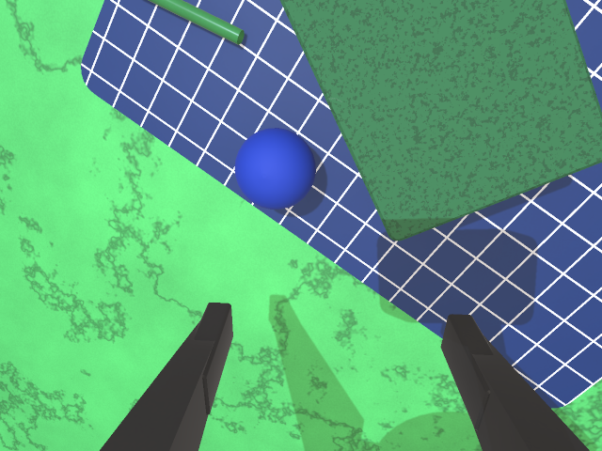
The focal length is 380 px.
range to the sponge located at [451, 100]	10.4 cm
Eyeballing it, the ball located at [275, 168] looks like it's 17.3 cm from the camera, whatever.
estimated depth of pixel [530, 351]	15.6 cm
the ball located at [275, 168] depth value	12.4 cm
